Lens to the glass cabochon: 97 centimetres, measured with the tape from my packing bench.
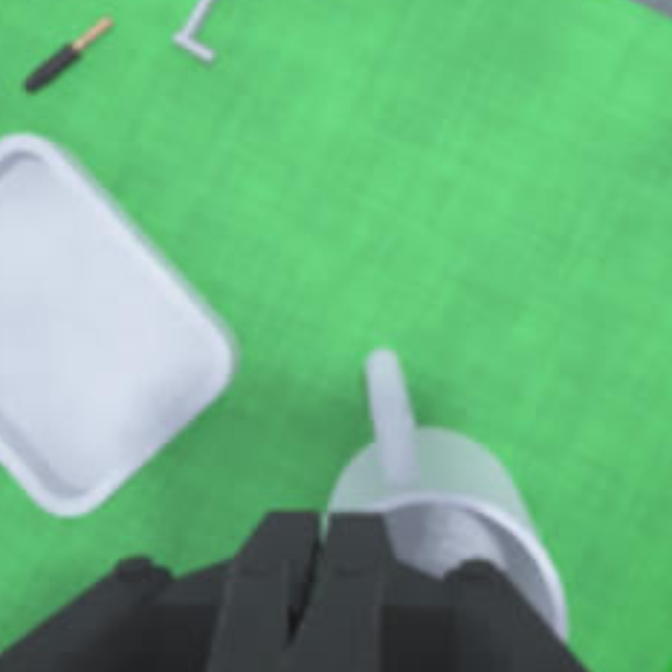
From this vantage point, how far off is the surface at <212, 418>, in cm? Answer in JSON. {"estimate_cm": 31.2}
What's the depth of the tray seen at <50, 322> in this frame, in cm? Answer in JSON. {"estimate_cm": 31.1}
